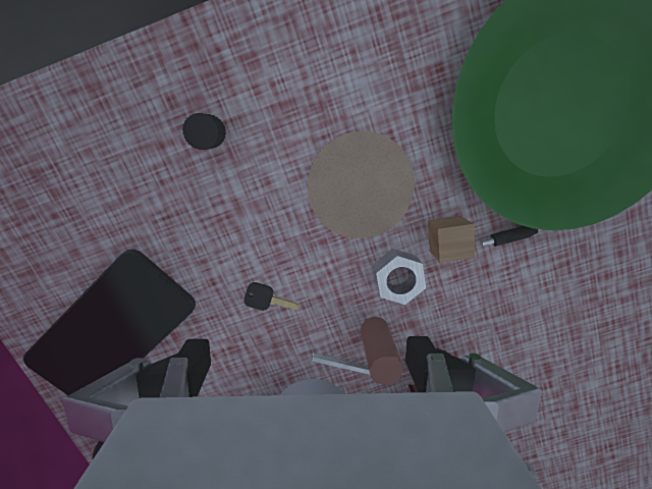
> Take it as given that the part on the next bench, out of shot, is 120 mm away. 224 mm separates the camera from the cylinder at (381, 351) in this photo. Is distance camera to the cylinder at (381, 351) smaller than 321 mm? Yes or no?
yes
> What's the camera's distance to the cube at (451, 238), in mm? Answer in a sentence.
The depth is 227 mm.
